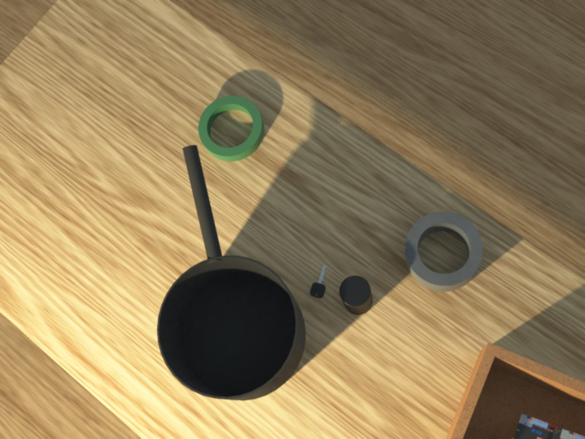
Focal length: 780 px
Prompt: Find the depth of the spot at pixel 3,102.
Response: 136.3 cm

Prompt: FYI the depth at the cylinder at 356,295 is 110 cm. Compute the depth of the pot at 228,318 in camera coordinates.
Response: 119.5 cm

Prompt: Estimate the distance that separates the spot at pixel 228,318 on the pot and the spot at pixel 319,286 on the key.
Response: 14.7 cm

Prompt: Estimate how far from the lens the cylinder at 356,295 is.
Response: 110 cm

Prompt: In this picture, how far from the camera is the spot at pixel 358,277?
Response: 110.6 cm

